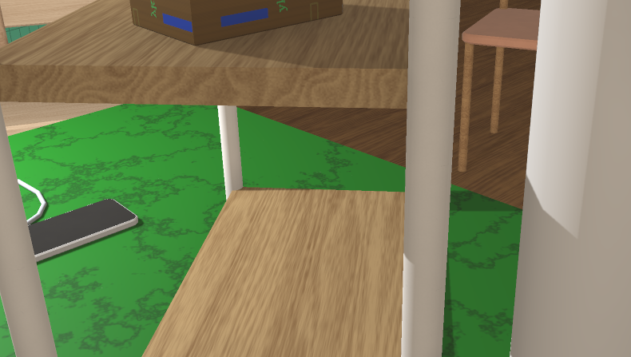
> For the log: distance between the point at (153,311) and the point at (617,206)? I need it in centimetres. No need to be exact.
50
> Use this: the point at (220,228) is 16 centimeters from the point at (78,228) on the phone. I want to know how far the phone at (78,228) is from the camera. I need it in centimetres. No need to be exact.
78
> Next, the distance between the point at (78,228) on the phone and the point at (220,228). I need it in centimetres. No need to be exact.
16
